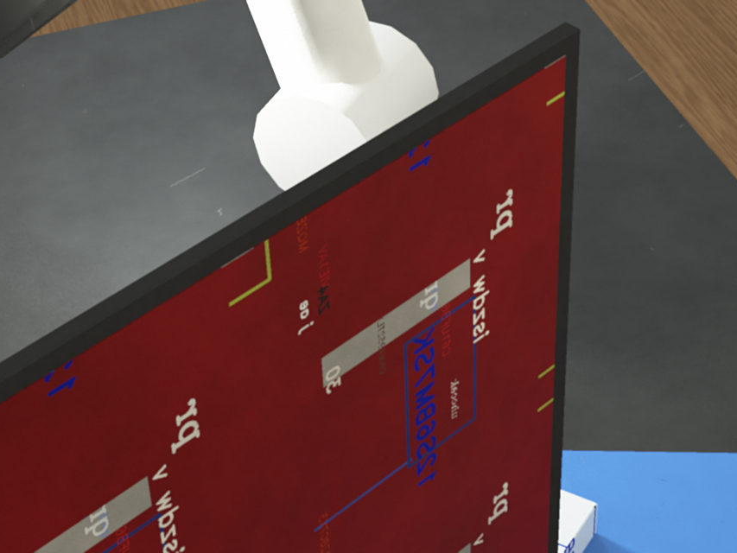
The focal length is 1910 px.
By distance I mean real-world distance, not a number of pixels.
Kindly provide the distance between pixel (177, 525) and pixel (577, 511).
481 millimeters.

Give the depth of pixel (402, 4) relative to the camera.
1658 millimeters.

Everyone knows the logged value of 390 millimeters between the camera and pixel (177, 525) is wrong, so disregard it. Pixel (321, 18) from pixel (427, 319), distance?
470 millimeters.

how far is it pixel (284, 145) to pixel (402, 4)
439 millimeters.

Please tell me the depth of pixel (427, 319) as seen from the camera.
778 millimeters.

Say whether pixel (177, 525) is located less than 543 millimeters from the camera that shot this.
No.

